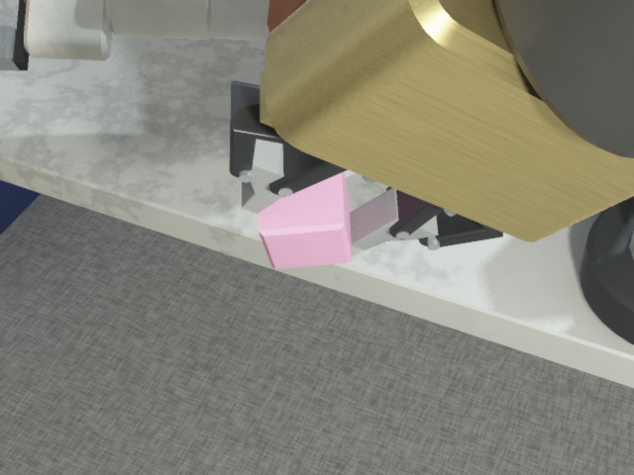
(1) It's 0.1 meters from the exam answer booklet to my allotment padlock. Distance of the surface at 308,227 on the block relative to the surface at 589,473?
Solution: Estimated: 1.402 meters.
